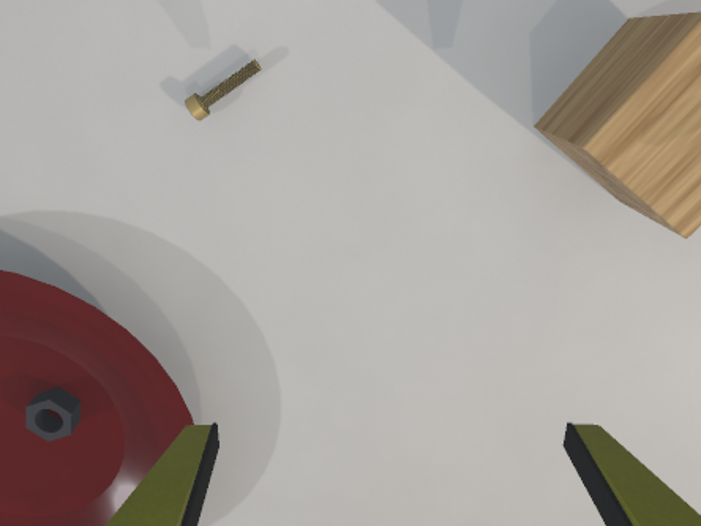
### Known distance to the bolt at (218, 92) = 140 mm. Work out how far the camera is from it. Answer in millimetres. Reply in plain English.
Measured from the camera, the bolt at (218, 92) is 140 mm away.

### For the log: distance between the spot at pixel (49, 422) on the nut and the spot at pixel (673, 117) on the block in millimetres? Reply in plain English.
As the crow flies, the spot at pixel (49, 422) on the nut to the spot at pixel (673, 117) on the block is 181 mm.

